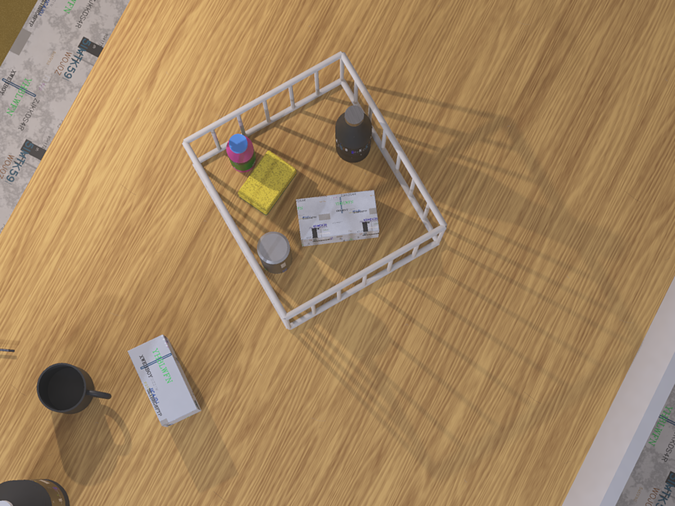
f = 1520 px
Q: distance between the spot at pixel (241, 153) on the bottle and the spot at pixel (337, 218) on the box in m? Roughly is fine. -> 0.2 m.
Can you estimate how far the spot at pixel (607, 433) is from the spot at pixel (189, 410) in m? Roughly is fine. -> 0.7 m.
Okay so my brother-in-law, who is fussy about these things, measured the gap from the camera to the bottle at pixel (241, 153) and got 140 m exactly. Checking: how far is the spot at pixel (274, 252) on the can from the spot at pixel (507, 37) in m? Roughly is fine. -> 0.6 m.
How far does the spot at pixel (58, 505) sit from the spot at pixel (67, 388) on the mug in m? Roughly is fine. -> 0.2 m.
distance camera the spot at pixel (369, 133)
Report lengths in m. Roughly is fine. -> 2.5 m.
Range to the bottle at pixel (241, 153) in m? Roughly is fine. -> It looks closer to 2.5 m, so I'd double-check that 140 m.
